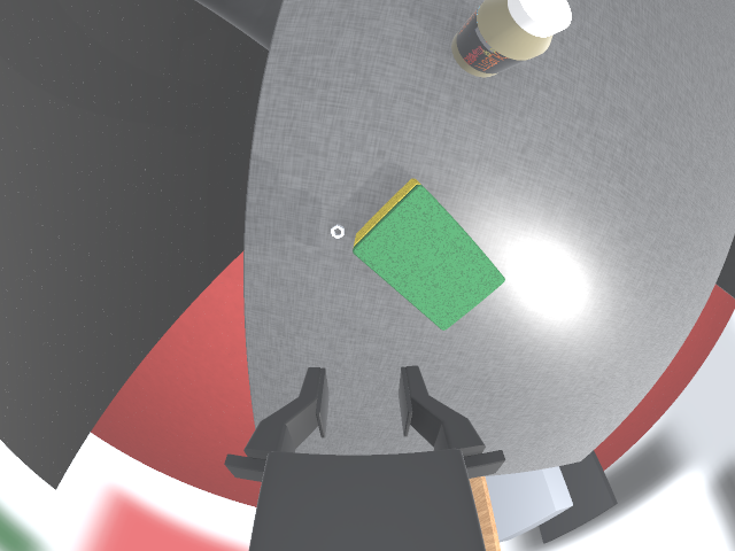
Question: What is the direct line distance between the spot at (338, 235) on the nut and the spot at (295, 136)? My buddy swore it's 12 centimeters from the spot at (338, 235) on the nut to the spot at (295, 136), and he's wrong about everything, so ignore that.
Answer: That's roughly 8.7 centimeters.

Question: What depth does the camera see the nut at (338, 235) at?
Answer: Roughly 22.8 centimeters from the viewpoint.

